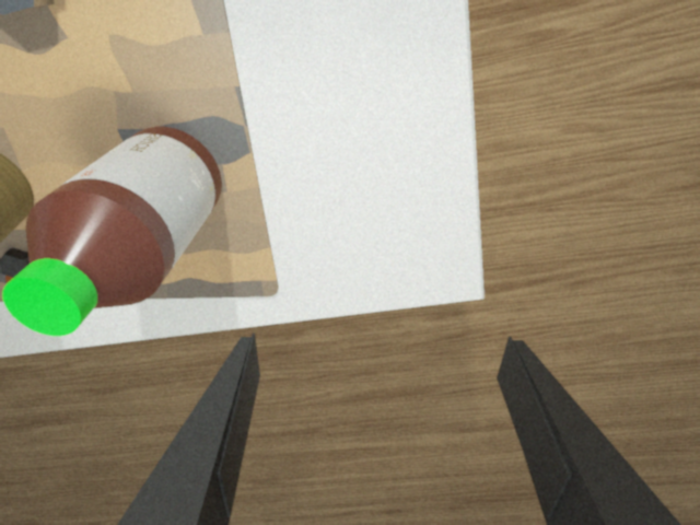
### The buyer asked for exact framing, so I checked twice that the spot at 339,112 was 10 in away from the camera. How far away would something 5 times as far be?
50 in

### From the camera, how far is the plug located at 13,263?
12.1 in

